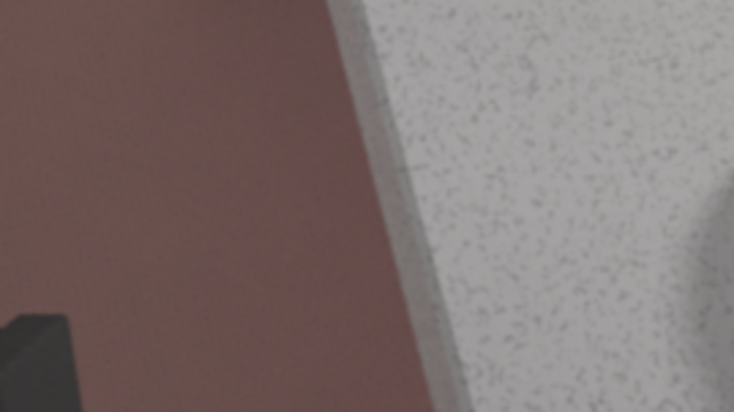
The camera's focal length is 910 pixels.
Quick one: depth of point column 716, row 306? 184 mm
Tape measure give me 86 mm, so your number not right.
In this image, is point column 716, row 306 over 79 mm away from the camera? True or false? True
